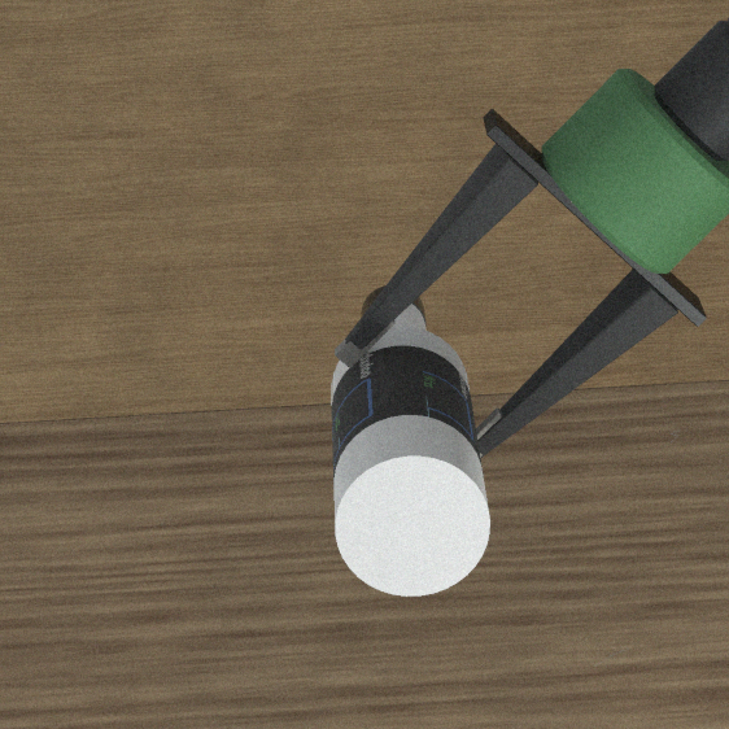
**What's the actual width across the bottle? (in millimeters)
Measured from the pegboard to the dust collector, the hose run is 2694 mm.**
Approximately 58 mm.

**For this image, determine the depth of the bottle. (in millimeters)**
Approximately 988 mm.

